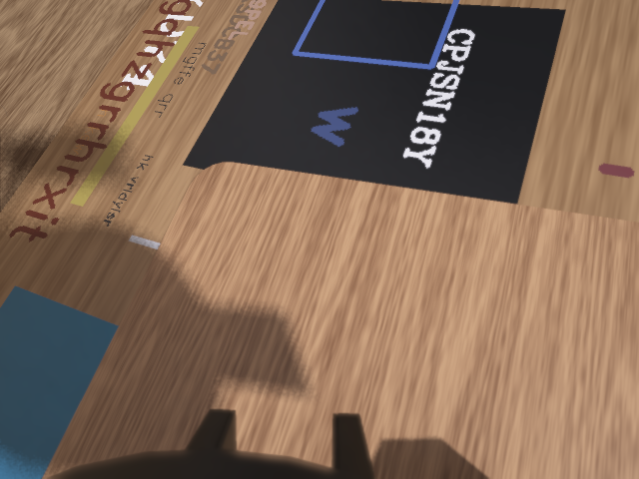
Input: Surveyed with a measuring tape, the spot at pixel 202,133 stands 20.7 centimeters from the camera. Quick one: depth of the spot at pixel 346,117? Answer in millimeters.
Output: The camera is 193 millimeters from the spot at pixel 346,117.
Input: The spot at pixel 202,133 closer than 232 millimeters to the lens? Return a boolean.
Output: True
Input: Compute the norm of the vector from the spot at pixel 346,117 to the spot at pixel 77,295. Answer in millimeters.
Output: It comes to 127 millimeters.
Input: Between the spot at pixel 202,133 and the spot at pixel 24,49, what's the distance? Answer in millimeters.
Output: Straight line: 255 millimeters.
